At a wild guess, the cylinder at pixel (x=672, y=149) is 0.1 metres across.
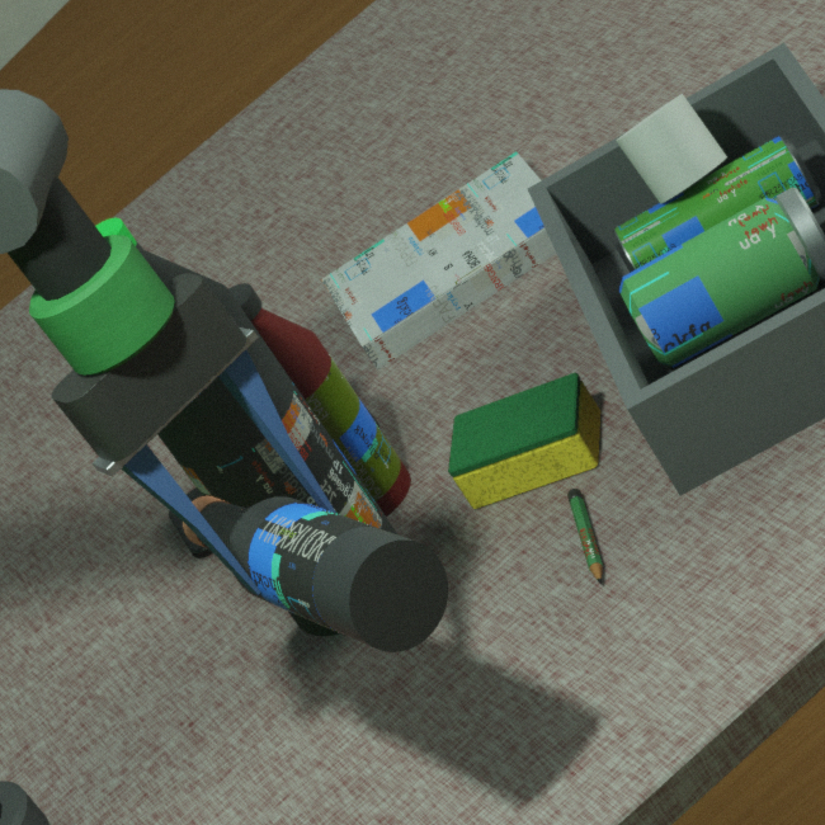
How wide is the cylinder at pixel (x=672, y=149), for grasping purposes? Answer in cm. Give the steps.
Depth ≈ 176.9 cm
Endpoints: (638, 172), (704, 125)
Size in the image = √((704 - 638)² + (172 - 125)²) = 81 px
Focal length ≈ 2670 px
Actual size = depth × size in the image / focal length = 176.9 × 81 / 2670 = 5.4 cm
